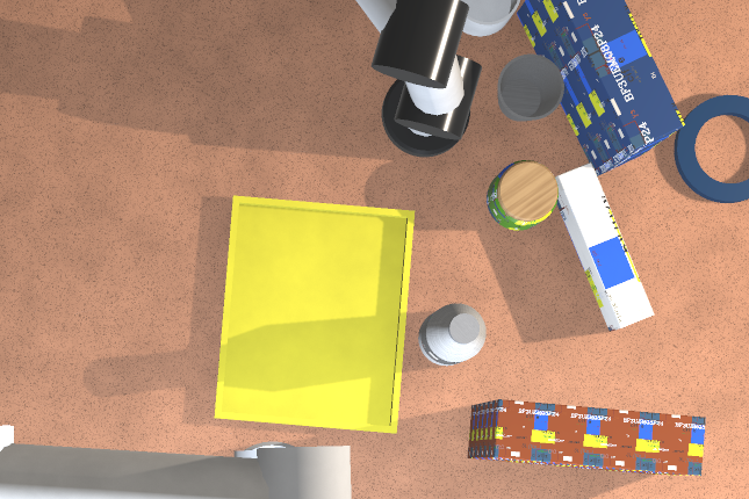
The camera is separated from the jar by 3.25 meters.
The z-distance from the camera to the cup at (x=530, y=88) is 3.36 meters.
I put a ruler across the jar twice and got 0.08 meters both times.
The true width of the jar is 0.08 meters.
